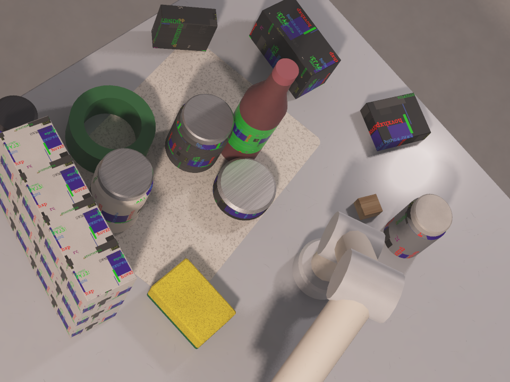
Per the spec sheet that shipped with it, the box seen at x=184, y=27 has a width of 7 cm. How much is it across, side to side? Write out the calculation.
Actual size = 7.0 cm (your figure)
Answer: 7.0 cm
